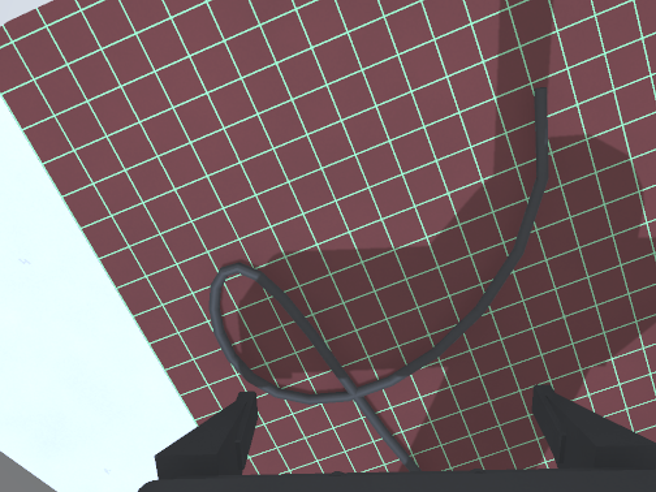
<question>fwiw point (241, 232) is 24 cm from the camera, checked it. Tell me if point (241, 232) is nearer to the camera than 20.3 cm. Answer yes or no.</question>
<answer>No</answer>
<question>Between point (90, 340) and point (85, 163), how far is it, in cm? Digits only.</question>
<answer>8.5</answer>
